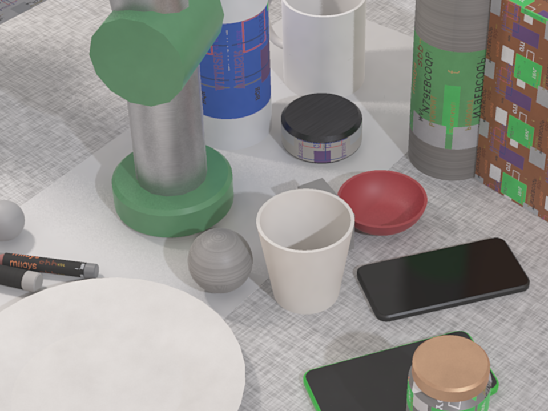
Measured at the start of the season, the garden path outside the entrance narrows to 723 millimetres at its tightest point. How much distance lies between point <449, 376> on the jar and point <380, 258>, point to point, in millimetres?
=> 276 millimetres
